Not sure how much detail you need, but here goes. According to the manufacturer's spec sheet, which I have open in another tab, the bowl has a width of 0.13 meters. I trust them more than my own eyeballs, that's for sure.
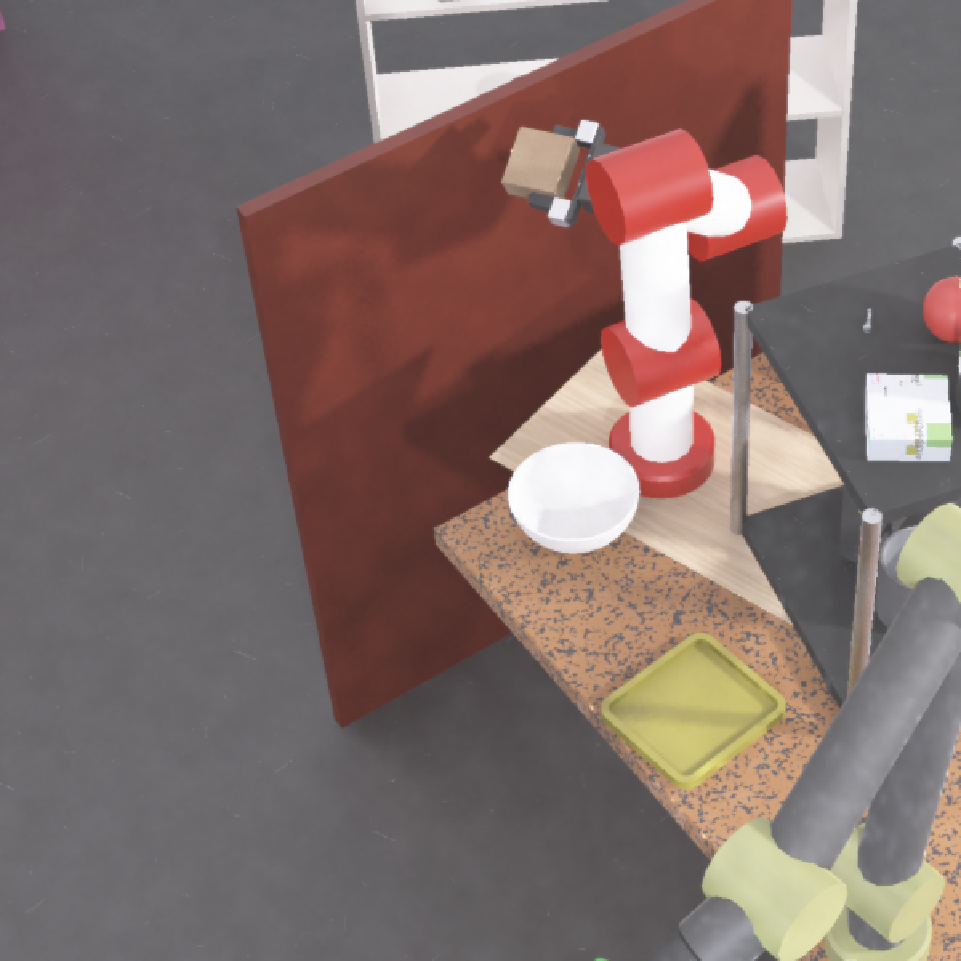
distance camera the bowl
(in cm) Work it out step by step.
Real size = 13.0 cm, as given
Opposite edges: (508, 497), (638, 497)
Size in the image = 638 - 508 = 130 px
Focal length ≈ 2370 px
Depth = focal length * real size / size in the image = 2370 * 13.0 / 130 = 237.0 cm
